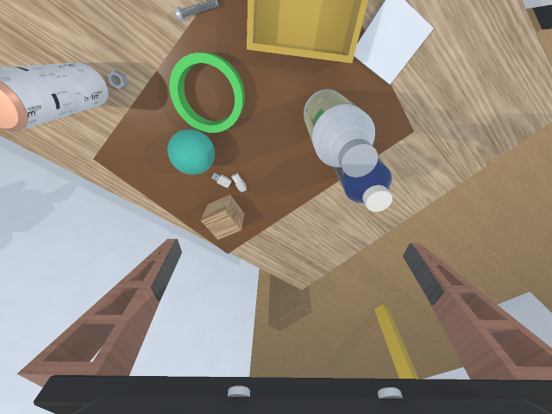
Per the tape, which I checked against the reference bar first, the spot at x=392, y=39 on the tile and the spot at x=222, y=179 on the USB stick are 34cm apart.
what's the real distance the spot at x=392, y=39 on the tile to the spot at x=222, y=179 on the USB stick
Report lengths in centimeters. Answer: 34cm.
